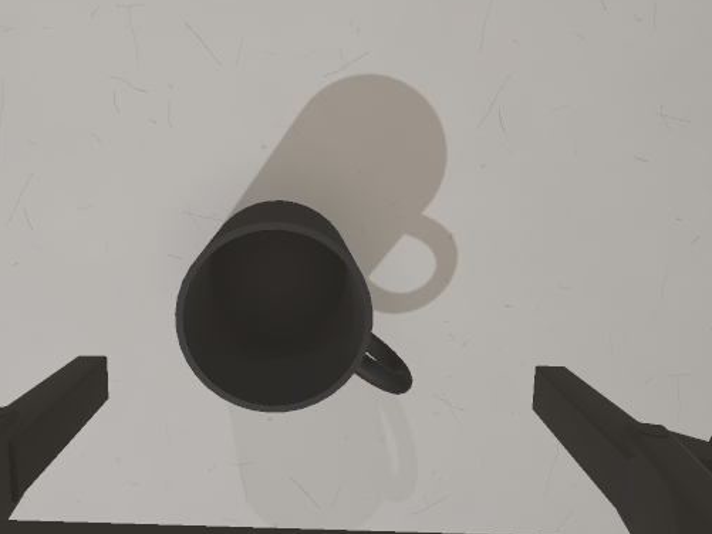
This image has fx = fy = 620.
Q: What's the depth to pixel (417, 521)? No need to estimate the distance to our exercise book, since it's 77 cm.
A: 37.6 cm
